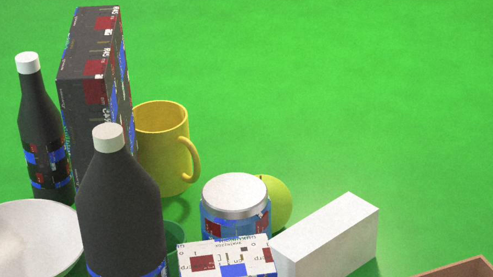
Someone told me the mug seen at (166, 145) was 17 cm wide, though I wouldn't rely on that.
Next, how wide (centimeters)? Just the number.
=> 8
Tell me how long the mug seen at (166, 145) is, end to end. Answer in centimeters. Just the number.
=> 14
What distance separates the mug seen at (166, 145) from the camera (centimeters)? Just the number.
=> 128
